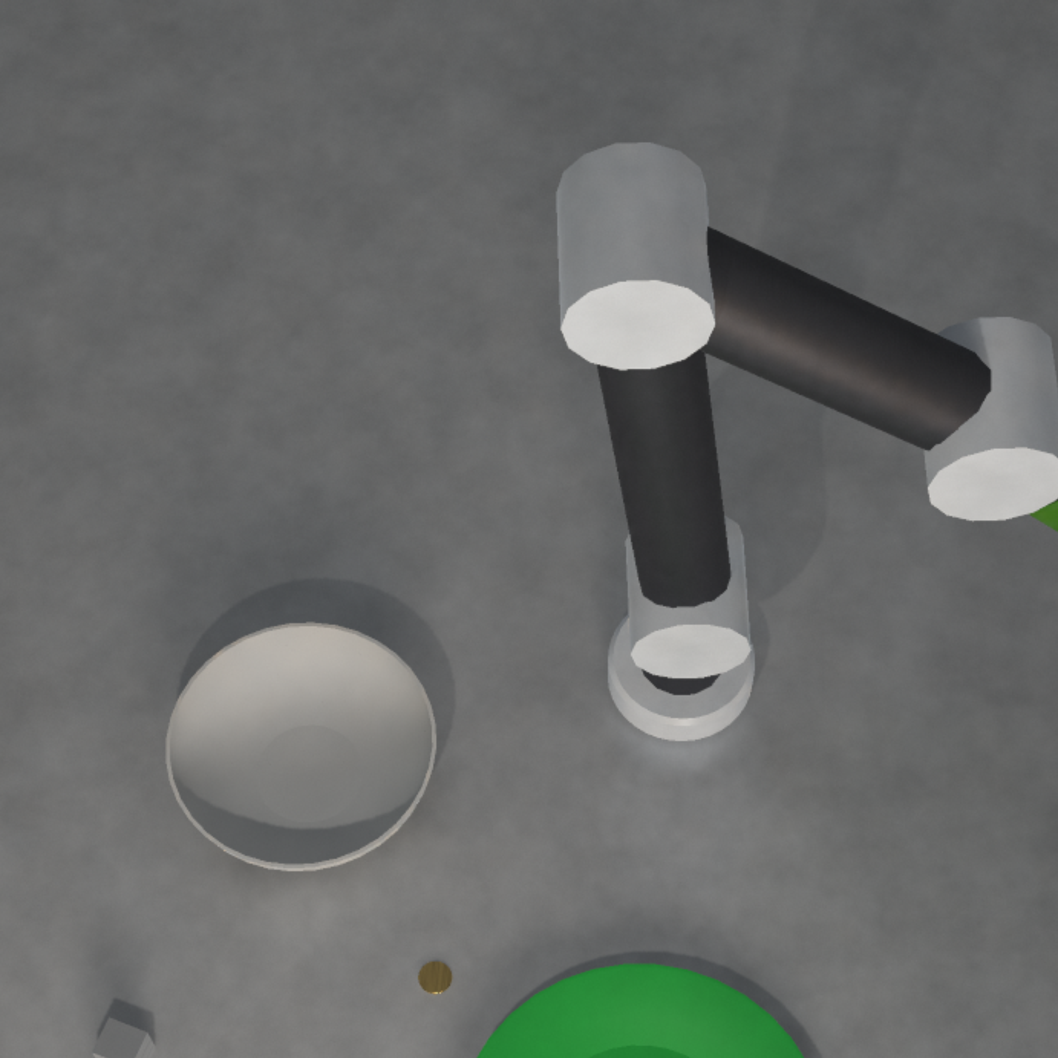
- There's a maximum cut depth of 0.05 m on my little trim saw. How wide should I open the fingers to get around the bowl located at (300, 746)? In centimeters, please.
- ~20 cm
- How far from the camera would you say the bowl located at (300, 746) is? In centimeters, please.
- ~176 cm
